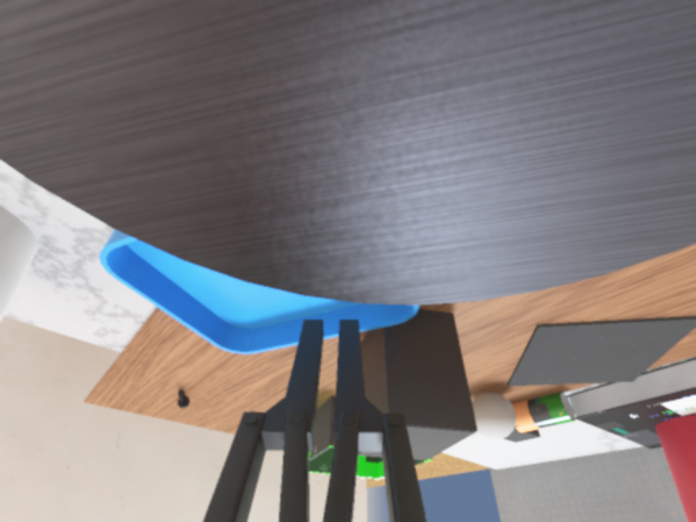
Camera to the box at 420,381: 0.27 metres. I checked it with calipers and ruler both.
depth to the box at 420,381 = 0.27 metres.
